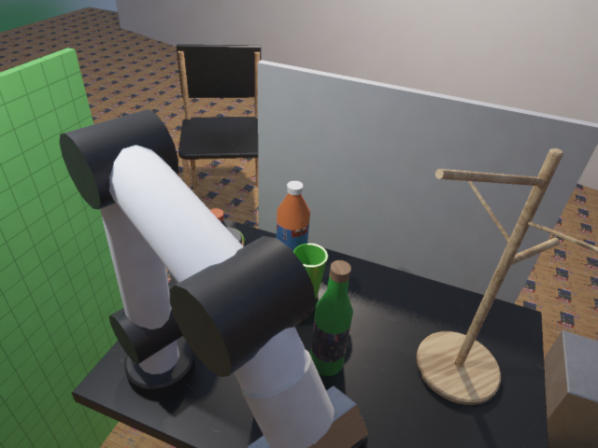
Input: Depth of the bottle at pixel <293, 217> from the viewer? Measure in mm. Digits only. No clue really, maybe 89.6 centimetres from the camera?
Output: 874
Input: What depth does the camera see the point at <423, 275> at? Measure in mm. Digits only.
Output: 1260
